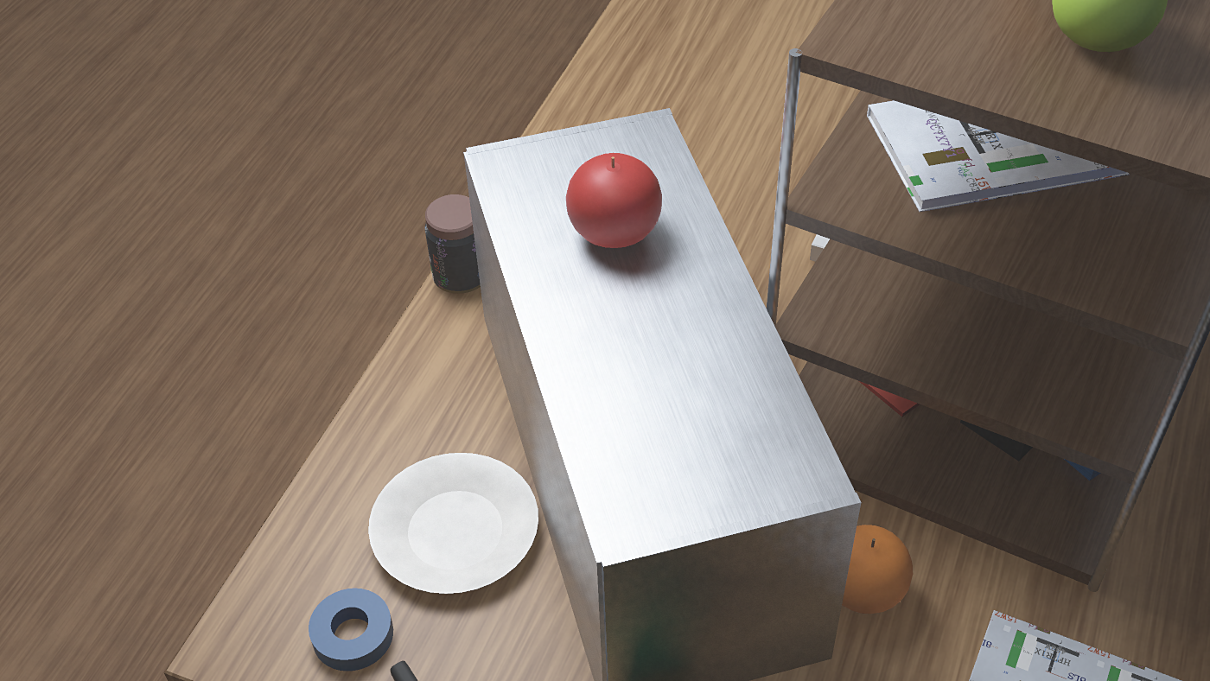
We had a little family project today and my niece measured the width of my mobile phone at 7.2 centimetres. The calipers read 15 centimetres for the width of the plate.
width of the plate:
15 centimetres
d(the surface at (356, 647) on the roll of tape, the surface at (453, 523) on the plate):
15 centimetres
